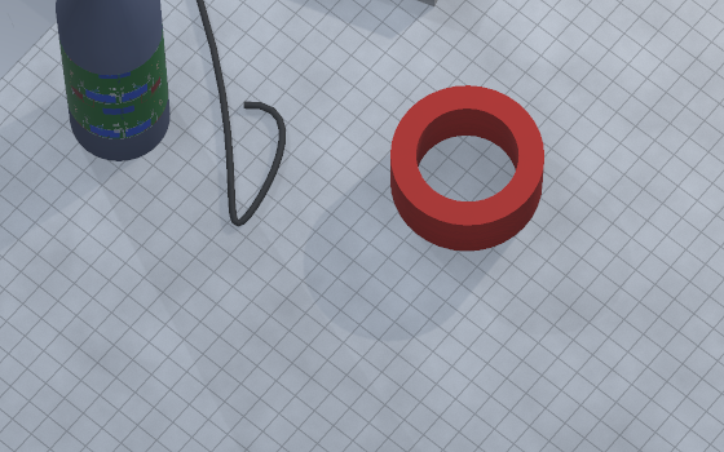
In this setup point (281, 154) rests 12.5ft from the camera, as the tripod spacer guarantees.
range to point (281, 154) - 12.5ft
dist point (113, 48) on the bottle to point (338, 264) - 0.9ft
